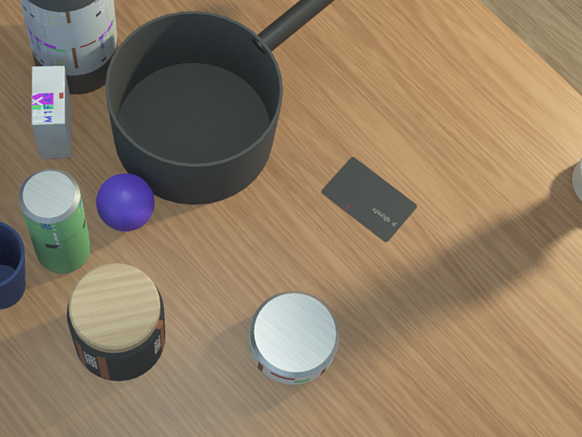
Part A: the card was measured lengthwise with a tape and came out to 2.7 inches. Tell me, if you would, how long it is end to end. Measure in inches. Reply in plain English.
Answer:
2.7 inches end to end.
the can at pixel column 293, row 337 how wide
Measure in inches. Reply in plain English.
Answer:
2.7 inches wide.
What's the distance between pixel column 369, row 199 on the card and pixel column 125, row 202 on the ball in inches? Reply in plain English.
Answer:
Straight line: 8 inches.
